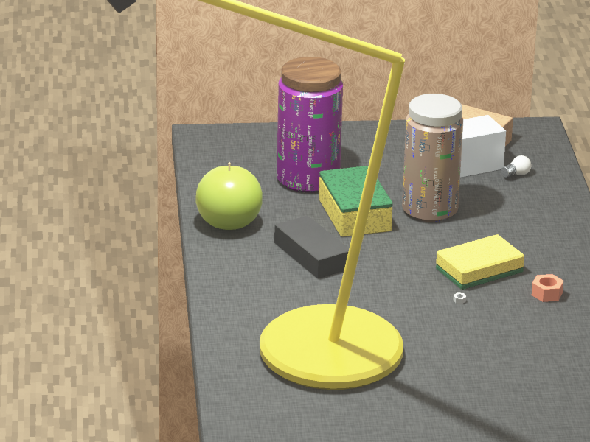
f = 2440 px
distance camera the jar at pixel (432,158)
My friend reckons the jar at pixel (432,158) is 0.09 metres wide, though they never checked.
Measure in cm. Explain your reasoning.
True size: about 6.7 cm
Opposite edges: (404, 155), (460, 159)
Apparent size = sqrt((460 - 404)^2 + (159 - 155)^2) = 56 px
Depth = focal length * true size / apparent size = 2440 * 6.7 / 56 = 291.9 cm
